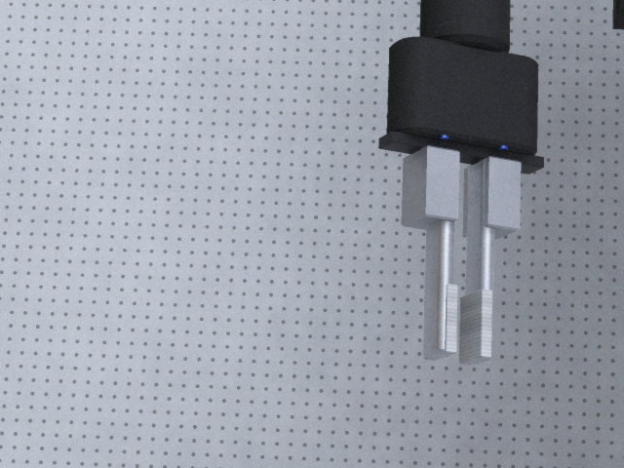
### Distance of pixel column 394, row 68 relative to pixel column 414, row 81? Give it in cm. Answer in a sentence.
That's roughly 1.6 cm.

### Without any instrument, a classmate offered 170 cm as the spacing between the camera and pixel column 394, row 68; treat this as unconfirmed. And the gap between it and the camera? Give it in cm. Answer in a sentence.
I'd say 120.4 cm.

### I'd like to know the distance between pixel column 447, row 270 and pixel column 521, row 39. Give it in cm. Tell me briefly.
Approximately 80.9 cm.

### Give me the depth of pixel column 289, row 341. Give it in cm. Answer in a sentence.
It's about 190.9 cm away.

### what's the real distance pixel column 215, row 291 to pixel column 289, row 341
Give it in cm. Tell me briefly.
7.2 cm or so.

